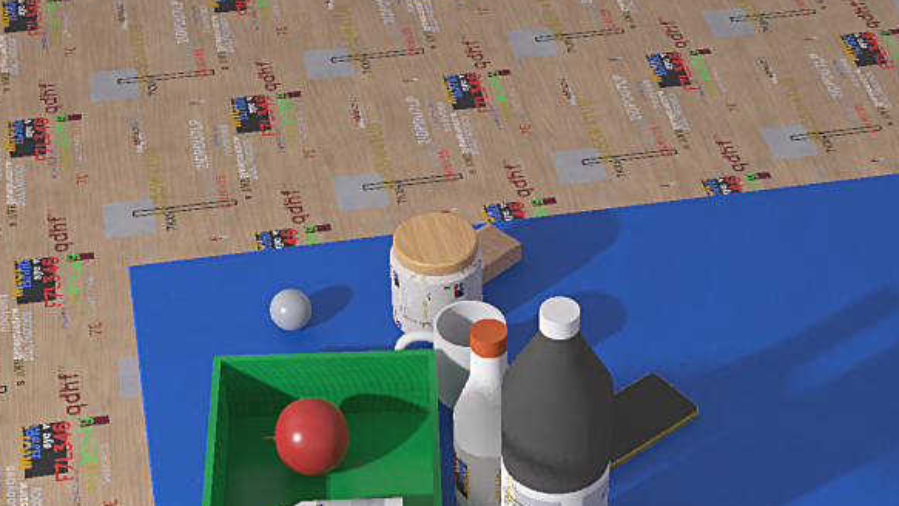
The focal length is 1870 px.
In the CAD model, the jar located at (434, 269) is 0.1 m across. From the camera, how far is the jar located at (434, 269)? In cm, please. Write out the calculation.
True size = 10.0 cm (from the question)
Edge pixels: (392, 274), (481, 269)
Size in pixels = √((481 - 392)² + (274 - 269)²) = 89 px
Depth = focal length × true size / size in pixels = 1870 × 10.0 / 89 = 210.1 cm
